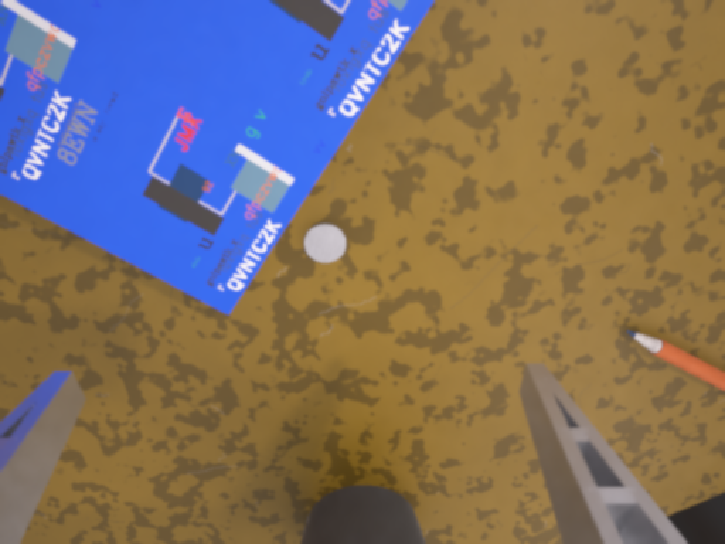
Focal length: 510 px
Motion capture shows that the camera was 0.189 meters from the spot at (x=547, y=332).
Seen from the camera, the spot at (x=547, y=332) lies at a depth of 0.189 meters.
